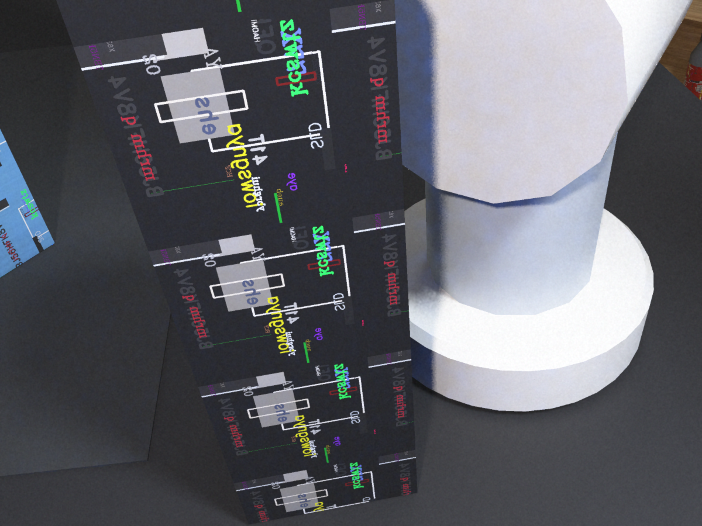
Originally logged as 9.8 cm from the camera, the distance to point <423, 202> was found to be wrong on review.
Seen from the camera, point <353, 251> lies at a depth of 20 cm.
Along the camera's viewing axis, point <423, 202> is 37.1 cm out.
